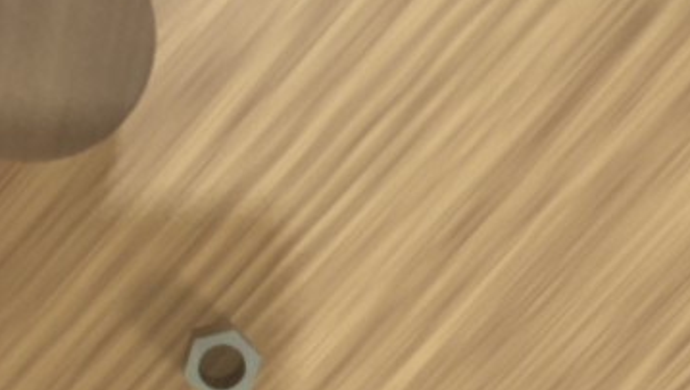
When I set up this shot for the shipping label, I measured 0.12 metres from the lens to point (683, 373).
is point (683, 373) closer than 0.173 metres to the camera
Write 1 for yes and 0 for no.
1
